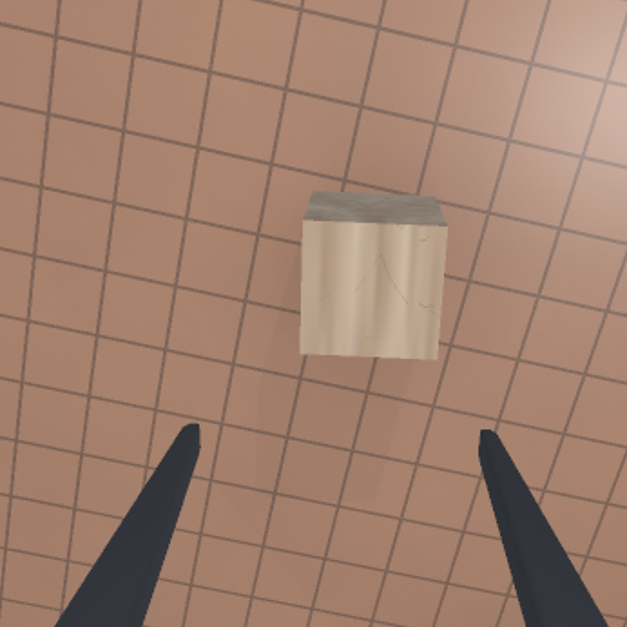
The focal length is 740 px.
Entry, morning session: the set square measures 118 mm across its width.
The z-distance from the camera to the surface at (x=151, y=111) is 198 mm.
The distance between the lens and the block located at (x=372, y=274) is 175 mm.
